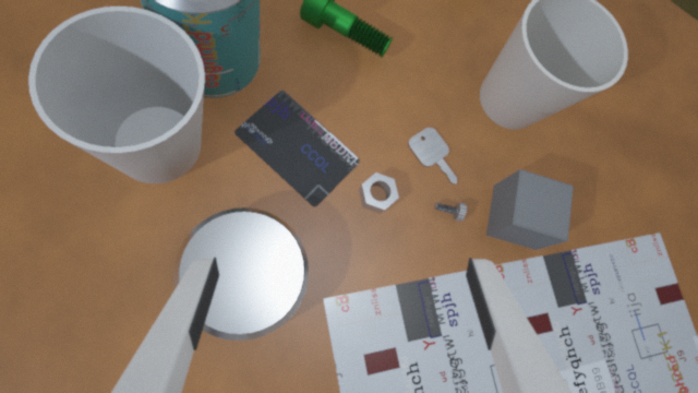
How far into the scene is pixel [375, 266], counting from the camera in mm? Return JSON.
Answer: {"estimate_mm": 348}
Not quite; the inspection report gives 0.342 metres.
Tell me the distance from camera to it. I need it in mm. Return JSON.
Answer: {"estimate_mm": 342}
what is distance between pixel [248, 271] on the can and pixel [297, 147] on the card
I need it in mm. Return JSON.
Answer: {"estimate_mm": 108}
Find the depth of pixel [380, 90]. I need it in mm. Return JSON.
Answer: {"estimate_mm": 383}
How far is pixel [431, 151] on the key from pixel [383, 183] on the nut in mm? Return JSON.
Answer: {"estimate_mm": 53}
